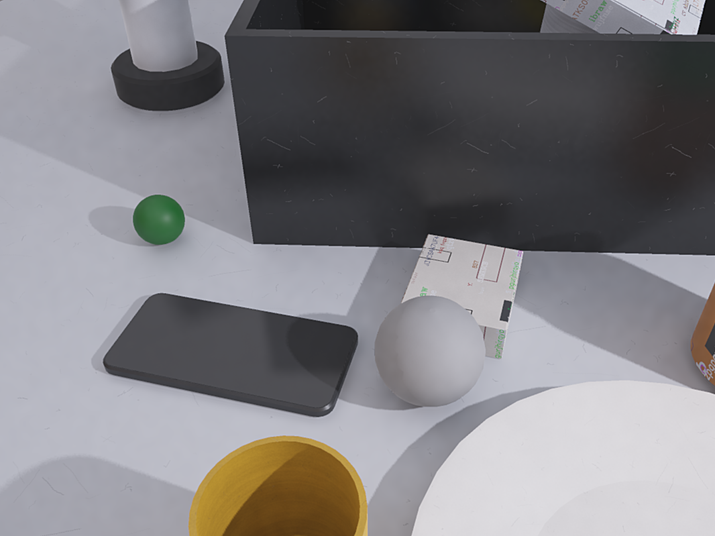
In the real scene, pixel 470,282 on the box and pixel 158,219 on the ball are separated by 9.5 in, point to point.
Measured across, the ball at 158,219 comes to 1.5 in.
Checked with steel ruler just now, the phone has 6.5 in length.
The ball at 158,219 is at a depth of 21.8 in.
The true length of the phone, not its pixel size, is 6.5 in.
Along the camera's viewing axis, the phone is 18.6 in out.
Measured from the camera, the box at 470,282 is 19.5 in away.
